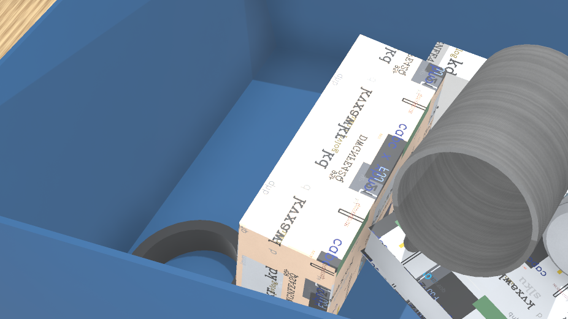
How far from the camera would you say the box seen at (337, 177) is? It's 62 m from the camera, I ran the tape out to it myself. I think there's been a mix-up: it looks like 62.4 centimetres, not 62 m.
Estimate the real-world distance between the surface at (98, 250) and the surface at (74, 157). The distance is about 22.2 centimetres.
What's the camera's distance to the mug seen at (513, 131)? The camera is 53.3 centimetres from the mug seen at (513, 131).
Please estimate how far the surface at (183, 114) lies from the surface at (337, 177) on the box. Straight line: 27.4 centimetres.
